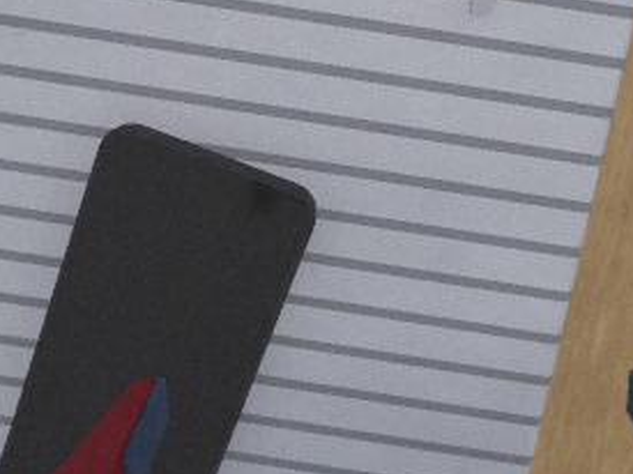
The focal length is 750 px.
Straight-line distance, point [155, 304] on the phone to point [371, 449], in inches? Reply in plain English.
It's about 3.4 in.
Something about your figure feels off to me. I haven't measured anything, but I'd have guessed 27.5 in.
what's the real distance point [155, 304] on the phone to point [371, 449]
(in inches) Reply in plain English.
Close to 3.4 in.
